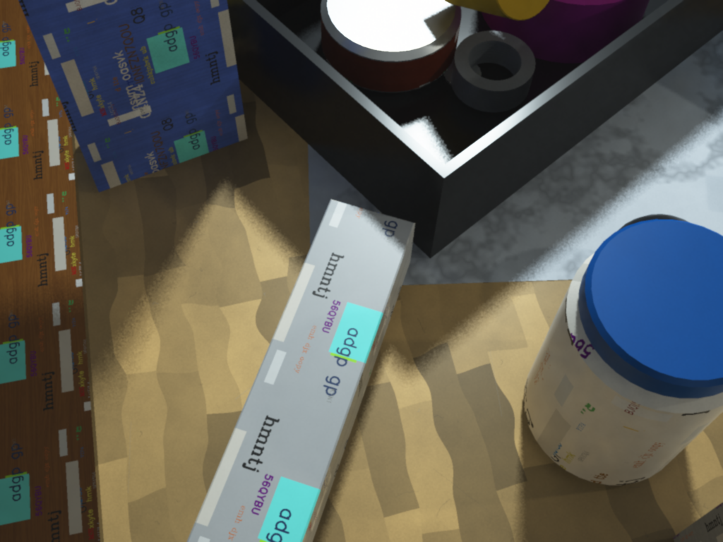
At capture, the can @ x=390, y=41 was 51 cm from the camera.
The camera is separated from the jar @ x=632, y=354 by 32.2 cm.
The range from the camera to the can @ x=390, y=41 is 51 cm.
